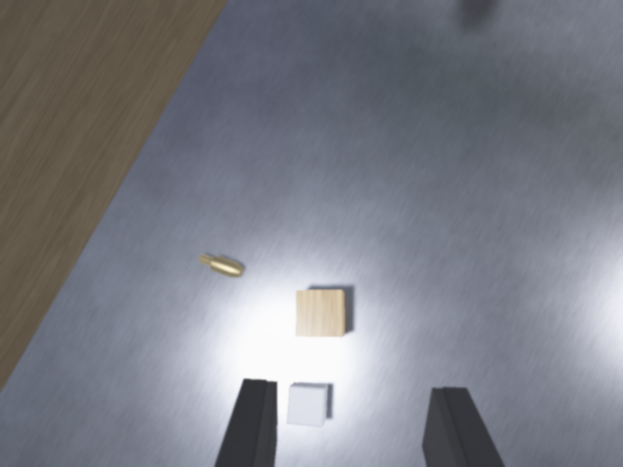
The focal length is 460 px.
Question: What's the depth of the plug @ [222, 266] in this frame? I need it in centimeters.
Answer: Somewhere near 39 centimeters.

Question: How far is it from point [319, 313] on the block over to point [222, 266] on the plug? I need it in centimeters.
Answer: 10 centimeters or so.

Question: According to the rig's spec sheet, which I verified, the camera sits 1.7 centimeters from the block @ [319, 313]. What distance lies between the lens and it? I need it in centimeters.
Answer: That 1.7 centimeters doesn't fit this picture. I'd estimate 35 centimeters.

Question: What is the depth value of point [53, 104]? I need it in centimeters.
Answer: Point [53, 104] sits about 148 centimeters away.

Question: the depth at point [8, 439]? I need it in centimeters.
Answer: Roughly 40 centimeters from the viewpoint.

